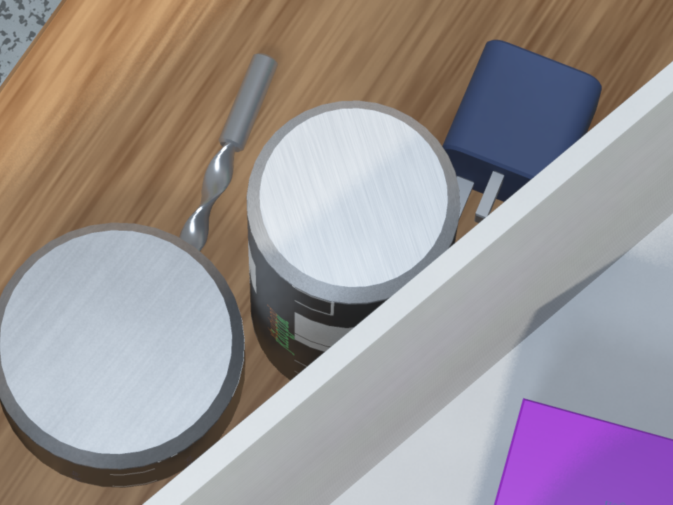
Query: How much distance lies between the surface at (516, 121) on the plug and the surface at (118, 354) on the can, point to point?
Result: roughly 0.156 metres
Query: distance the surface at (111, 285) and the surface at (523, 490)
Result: roughly 0.156 metres
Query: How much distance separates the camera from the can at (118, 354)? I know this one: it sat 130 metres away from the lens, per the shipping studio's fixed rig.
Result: I think there's been a mix-up: it looks like 1.093 metres, not 130 metres.
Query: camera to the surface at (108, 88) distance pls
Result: roughly 1.158 metres
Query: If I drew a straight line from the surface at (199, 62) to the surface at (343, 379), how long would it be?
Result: roughly 0.228 metres
